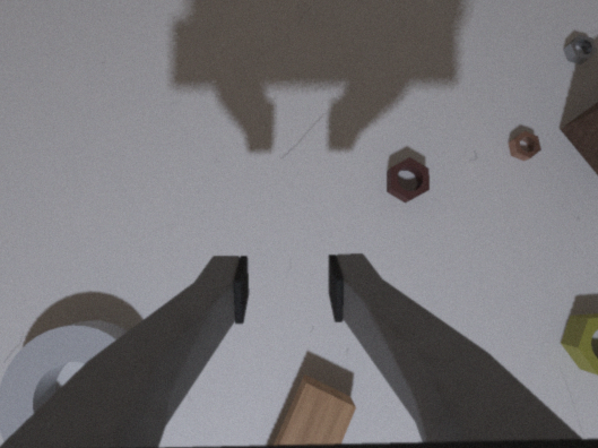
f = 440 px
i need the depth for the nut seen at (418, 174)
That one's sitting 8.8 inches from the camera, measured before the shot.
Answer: 8.8 inches
